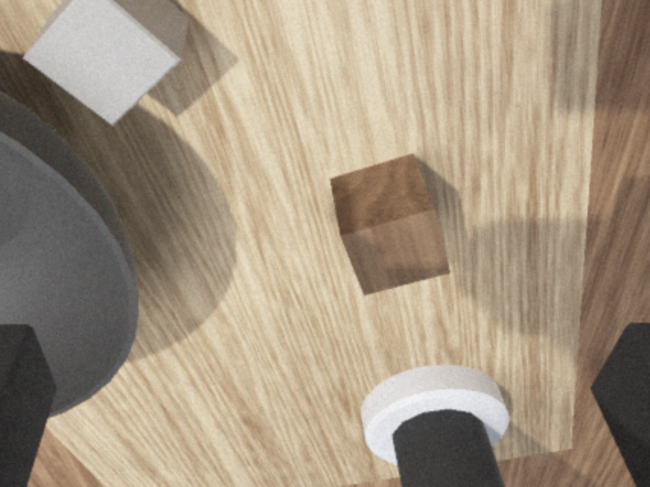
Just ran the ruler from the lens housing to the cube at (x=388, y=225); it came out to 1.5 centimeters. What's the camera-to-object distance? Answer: Roughly 24.5 centimeters. The 1.5 centimeters figure must have the wrong number or unit.
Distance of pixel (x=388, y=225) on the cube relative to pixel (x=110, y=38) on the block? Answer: approximately 12.7 centimeters
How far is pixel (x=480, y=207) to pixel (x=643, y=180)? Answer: approximately 7.6 centimeters
